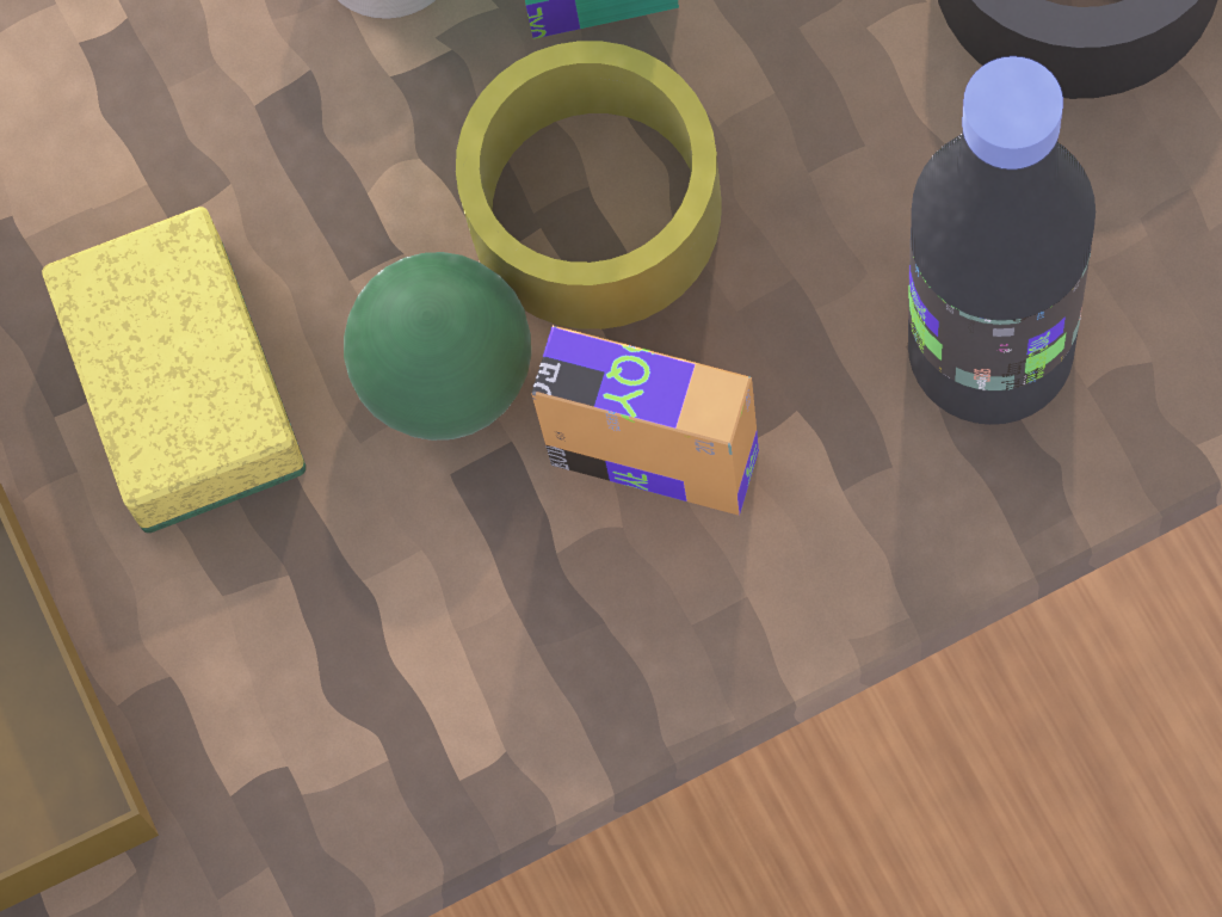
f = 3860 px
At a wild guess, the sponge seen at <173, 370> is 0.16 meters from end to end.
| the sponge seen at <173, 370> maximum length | 0.1 meters |
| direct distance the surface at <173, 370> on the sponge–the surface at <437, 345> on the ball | 0.1 meters |
